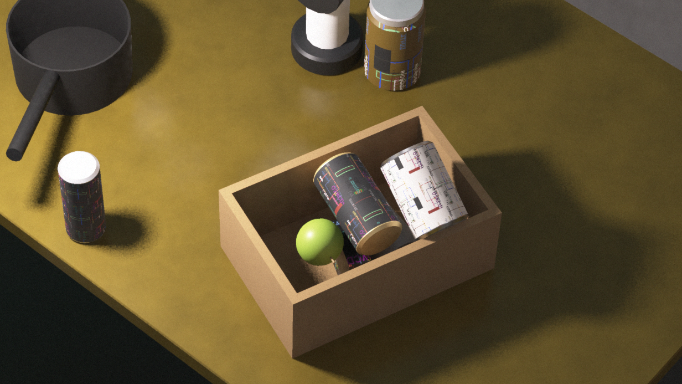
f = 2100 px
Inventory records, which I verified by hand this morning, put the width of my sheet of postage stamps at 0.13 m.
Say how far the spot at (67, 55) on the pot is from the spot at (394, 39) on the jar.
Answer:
0.47 m
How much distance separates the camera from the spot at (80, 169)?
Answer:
2.67 m
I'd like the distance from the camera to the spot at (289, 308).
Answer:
2.59 m
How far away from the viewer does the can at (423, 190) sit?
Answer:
2.62 m
